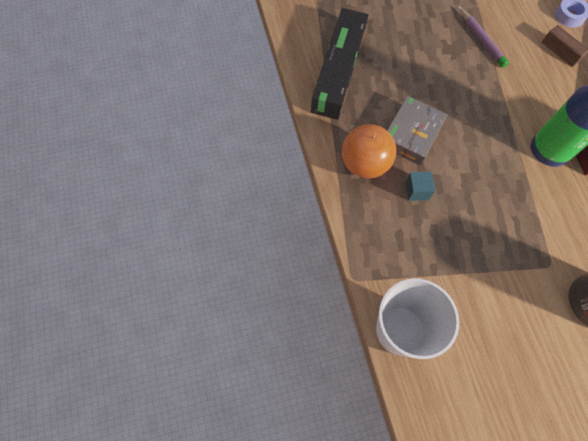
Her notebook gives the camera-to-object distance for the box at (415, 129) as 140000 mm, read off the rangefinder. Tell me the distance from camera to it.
That 140000 mm doesn't fit this picture. I'd estimate 714 mm.
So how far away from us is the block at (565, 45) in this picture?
Maybe 783 mm.
